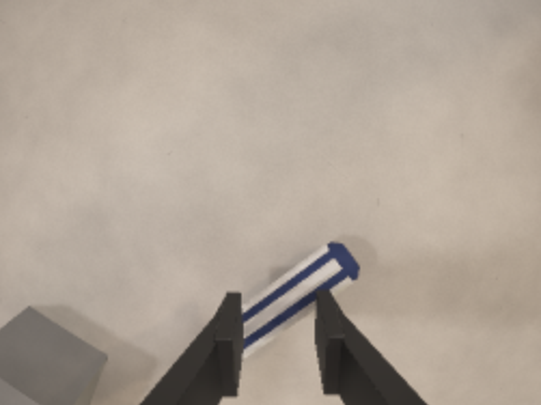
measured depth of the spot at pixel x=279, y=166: 144 mm
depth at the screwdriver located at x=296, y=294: 133 mm
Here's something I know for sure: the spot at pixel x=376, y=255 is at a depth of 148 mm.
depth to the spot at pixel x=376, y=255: 148 mm
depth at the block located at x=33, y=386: 119 mm
